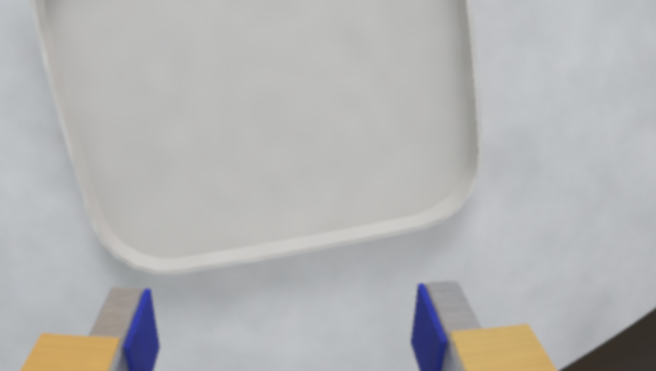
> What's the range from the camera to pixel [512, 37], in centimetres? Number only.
35.1
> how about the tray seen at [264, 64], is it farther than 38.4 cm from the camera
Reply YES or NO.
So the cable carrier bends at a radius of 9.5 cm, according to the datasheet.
NO
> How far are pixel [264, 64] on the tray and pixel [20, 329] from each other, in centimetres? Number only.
28.6
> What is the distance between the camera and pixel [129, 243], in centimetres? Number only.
36.7
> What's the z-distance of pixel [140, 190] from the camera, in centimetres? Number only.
35.4
